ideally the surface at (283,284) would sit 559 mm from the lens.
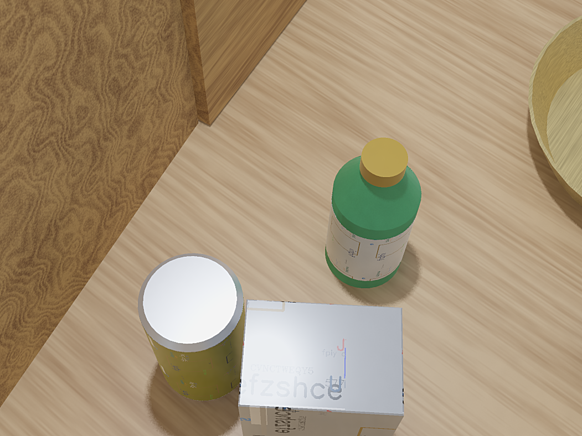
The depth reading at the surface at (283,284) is 633 mm.
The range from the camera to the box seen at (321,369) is 432 mm.
